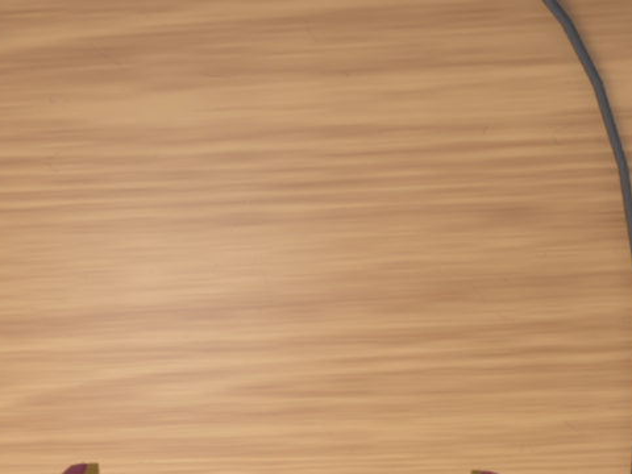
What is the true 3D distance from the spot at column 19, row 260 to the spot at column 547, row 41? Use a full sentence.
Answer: Taking depth into account, the spot at column 19, row 260 and the spot at column 547, row 41 are 21.9 centimeters apart.
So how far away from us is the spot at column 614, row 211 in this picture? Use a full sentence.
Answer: The spot at column 614, row 211 sits 26.5 centimeters from the camera.
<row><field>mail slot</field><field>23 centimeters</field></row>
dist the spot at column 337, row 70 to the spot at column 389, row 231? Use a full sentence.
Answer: Measured in 3D, the distance from the spot at column 337, row 70 to the spot at column 389, row 231 is 6.9 centimeters.
